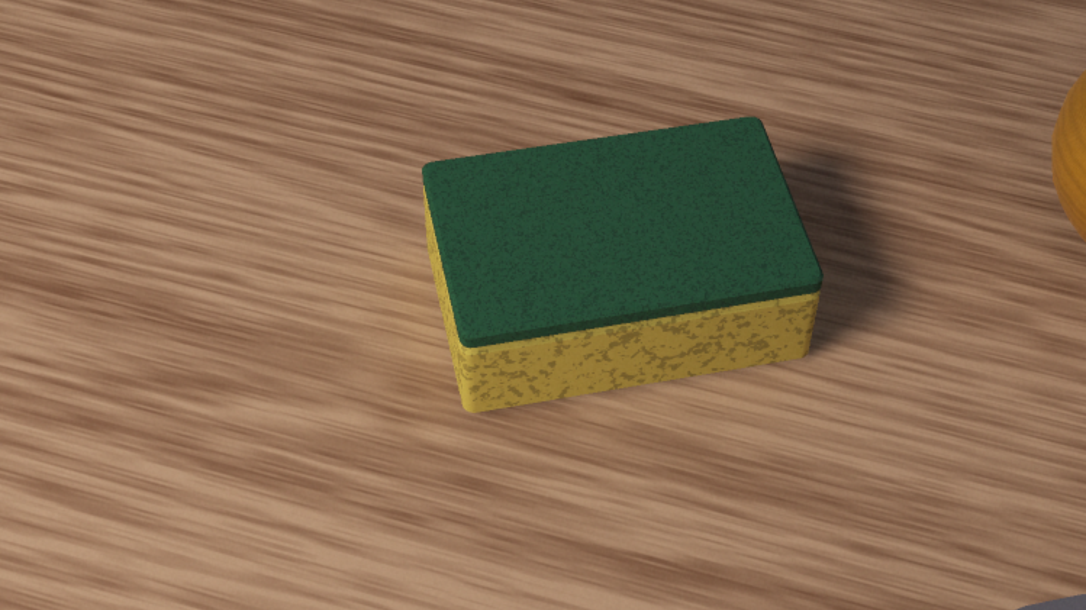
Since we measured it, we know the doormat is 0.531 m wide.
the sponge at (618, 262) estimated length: 0.101 m
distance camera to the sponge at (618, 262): 0.475 m
